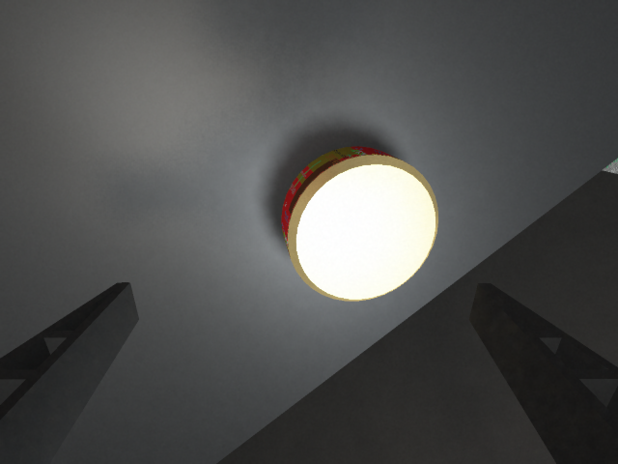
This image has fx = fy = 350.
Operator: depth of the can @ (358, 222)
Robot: 17.9 cm
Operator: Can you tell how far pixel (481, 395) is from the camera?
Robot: 35.3 cm
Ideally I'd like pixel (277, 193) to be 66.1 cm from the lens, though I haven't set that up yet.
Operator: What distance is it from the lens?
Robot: 20.1 cm
